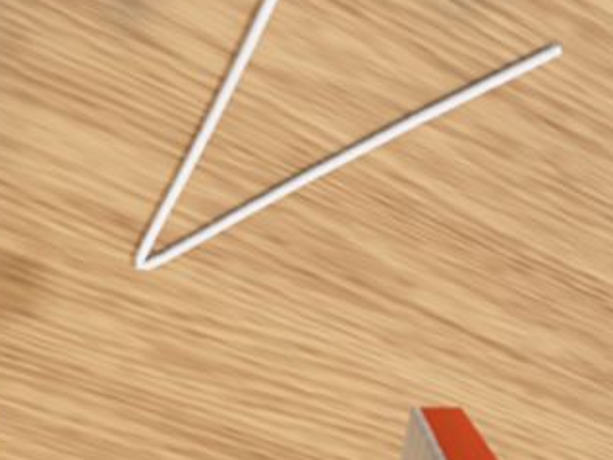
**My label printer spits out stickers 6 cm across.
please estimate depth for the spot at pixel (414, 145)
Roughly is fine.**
Its depth is about 20 cm.

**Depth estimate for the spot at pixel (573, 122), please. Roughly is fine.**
About 20 cm.

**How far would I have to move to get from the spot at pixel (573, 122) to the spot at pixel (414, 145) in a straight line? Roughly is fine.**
Looks like 5 cm.

